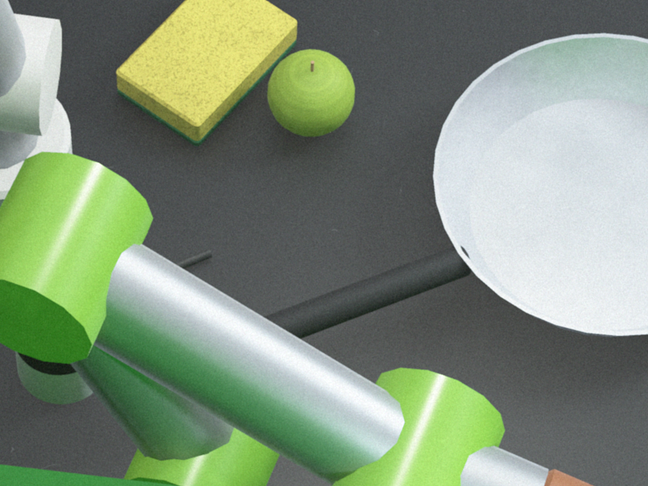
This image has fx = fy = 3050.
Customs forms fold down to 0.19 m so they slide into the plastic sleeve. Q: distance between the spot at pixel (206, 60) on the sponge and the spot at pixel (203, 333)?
From the spot at pixel (206, 60) on the sponge to the spot at pixel (203, 333) it is 0.49 m.
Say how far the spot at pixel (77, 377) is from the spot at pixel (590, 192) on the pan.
From the spot at pixel (590, 192) on the pan to the spot at pixel (77, 377) it is 0.38 m.
